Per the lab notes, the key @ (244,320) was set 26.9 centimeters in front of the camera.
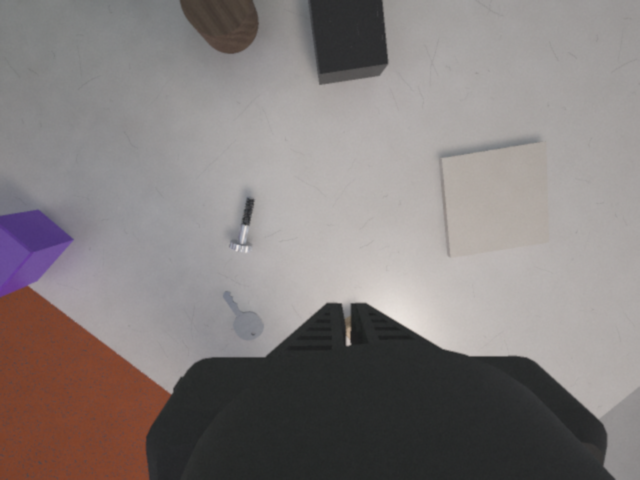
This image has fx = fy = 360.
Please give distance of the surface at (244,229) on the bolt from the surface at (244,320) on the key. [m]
0.072 metres
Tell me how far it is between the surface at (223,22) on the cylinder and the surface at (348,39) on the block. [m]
0.071 metres
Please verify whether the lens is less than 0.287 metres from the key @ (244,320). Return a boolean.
true
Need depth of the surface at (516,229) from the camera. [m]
0.253 metres
